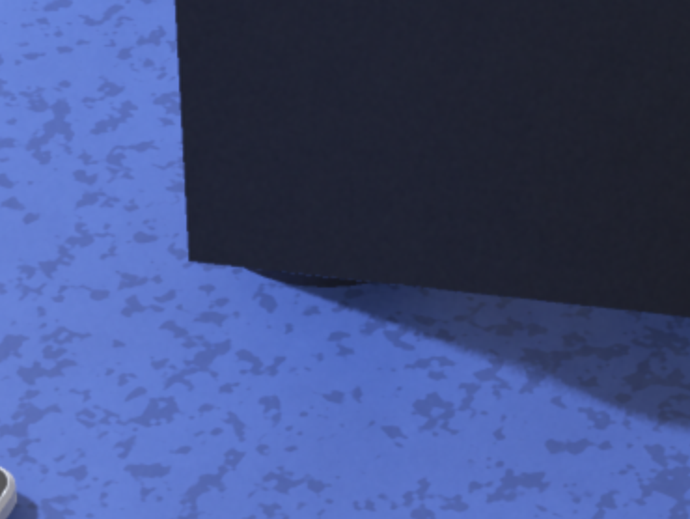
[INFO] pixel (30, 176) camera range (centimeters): 113
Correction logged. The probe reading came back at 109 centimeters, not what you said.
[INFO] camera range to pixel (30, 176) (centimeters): 109
